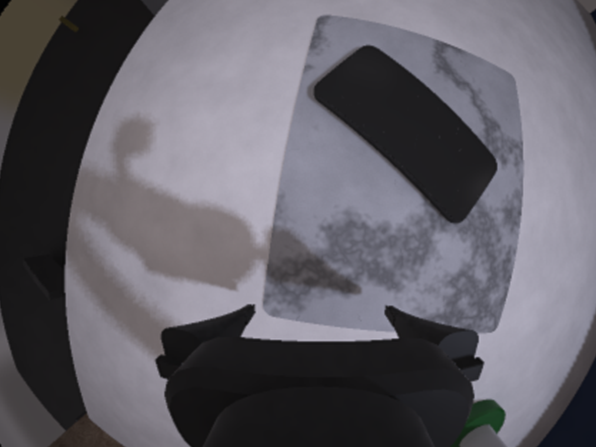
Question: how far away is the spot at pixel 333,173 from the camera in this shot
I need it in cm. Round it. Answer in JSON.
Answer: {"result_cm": 17}

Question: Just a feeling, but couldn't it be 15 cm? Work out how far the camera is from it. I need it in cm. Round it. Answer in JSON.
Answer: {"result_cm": 17}

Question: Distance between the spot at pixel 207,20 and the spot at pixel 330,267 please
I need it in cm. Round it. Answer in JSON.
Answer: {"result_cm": 27}

